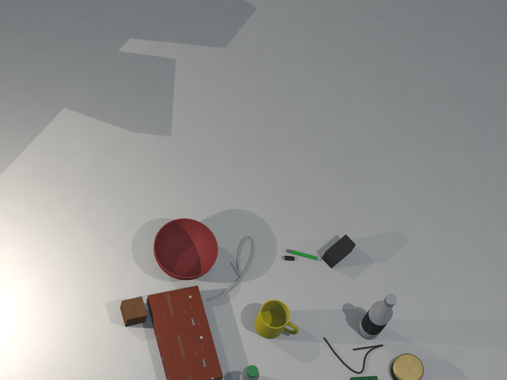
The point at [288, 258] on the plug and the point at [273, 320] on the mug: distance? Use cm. 19 centimetres.
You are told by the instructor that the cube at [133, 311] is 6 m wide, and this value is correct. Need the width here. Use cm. 6 m can't be right. It looks like about 6 centimetres.
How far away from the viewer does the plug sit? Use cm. 369 centimetres.
